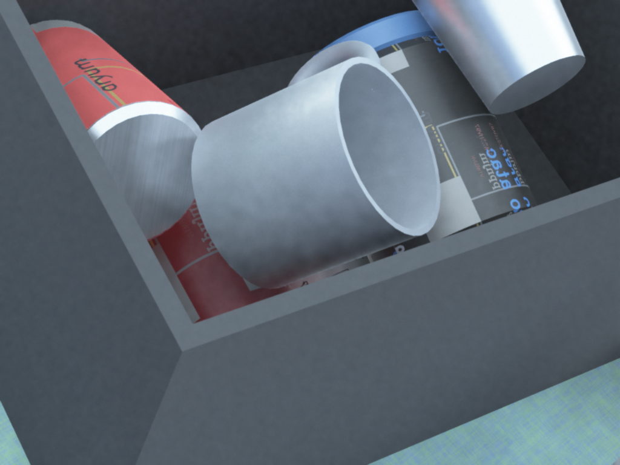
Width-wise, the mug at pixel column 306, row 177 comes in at 11.4 cm.
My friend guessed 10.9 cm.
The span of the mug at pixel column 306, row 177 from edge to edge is 11.4 cm.
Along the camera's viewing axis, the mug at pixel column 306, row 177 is 62.4 cm out.
